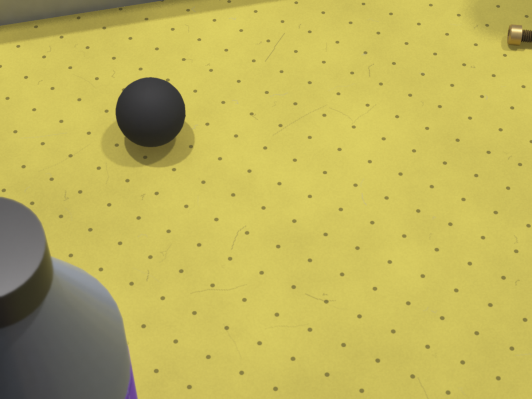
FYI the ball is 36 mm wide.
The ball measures 36 mm across.
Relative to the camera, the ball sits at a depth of 598 mm.
